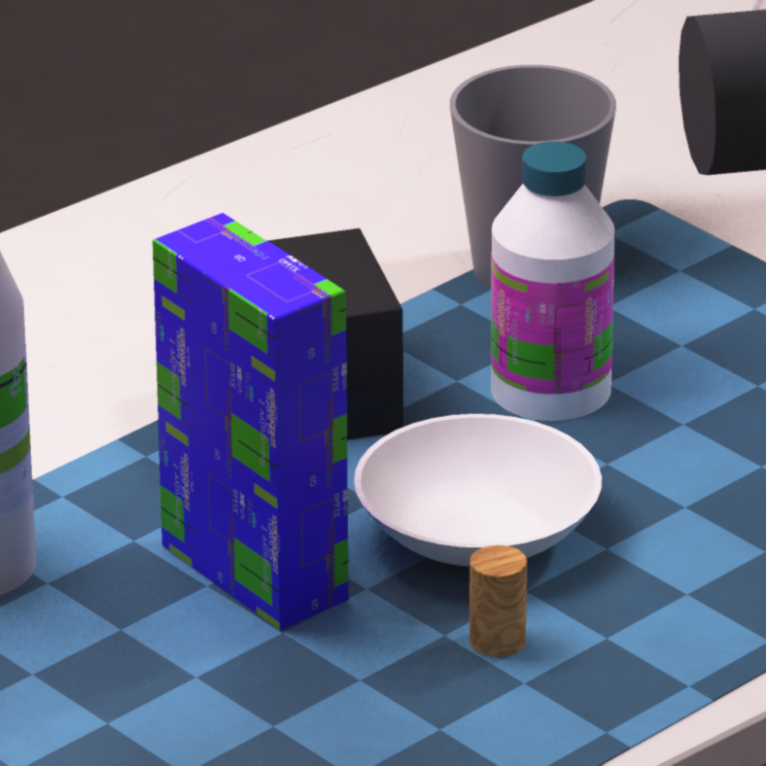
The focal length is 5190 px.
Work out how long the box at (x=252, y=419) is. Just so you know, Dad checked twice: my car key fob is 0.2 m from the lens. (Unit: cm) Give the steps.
Depth ≈ 233.2 cm
Edges: (247, 229), (260, 615)
Size in pixels = sqrt((260 - 247)^2 + (615 - 229)^2) = 386 px
Physical size = depth * size in pixels / focal length = 233.2 * 386 / 5190 = 17.3 cm
